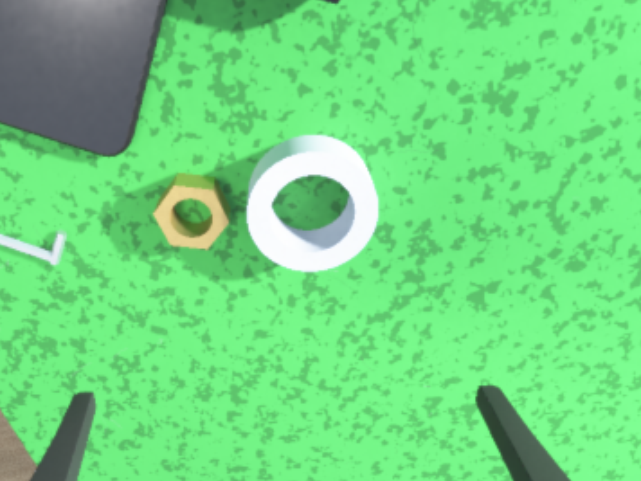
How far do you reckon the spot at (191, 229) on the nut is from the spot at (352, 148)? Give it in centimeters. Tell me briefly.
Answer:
Roughly 7.1 centimetres in a straight line.
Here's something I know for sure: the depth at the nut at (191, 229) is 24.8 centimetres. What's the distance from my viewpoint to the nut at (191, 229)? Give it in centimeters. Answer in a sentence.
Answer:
You said it's 24.8 centimetres.
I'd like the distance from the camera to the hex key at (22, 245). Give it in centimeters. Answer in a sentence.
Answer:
The depth is 24.8 centimetres.
